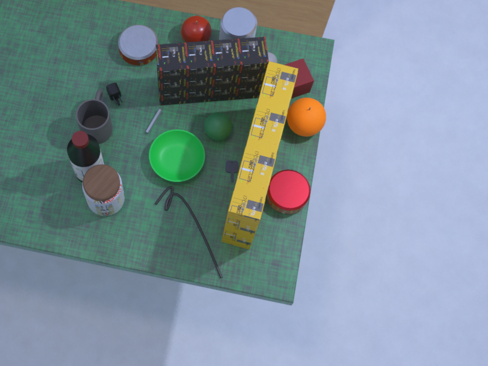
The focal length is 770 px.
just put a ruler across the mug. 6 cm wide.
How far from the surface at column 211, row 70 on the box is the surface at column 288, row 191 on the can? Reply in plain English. A straight line from the surface at column 288, row 191 on the can to the surface at column 211, row 70 on the box would be 25 cm long.
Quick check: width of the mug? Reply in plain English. The span of the mug from edge to edge is 6 cm.
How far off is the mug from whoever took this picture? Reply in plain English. Measured from the camera, the mug is 139 cm away.
